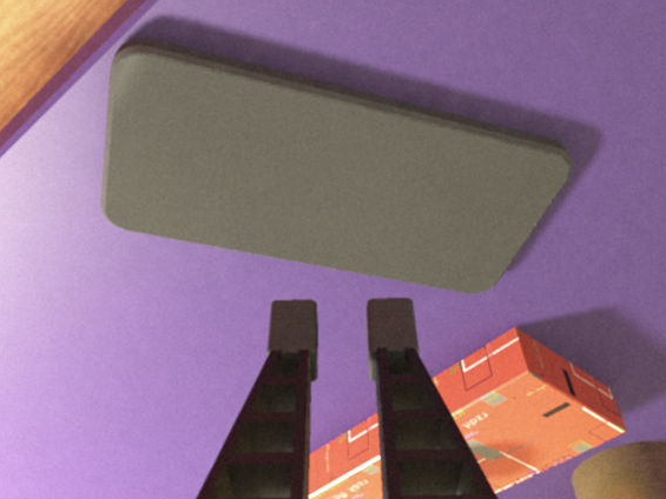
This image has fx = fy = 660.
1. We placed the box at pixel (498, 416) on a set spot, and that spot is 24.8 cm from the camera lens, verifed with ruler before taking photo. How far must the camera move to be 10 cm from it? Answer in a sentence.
That comes to 14.8 cm.
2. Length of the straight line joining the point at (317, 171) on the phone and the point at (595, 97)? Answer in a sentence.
The Euclidean distance from the point at (317, 171) on the phone to the point at (595, 97) measures 7.8 cm.
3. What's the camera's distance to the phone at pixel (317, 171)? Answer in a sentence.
In camera coordinates, the phone at pixel (317, 171) has a depth of 18.3 cm.
